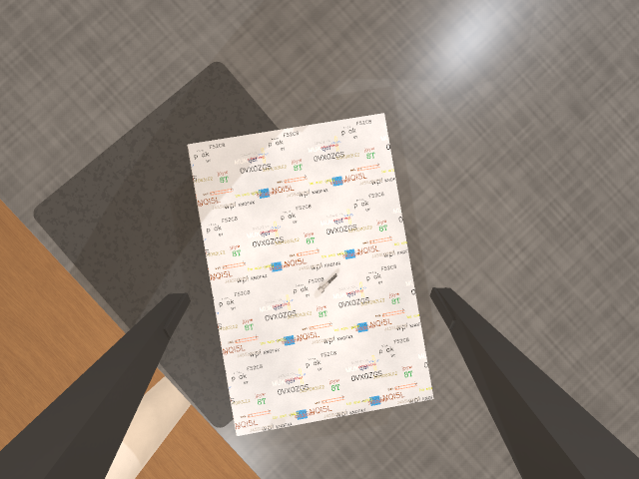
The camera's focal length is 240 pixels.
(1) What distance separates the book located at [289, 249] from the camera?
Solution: About 19.3 centimetres from the camera.
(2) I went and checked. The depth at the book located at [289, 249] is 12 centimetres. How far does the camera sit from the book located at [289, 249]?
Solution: That's 12 centimetres.
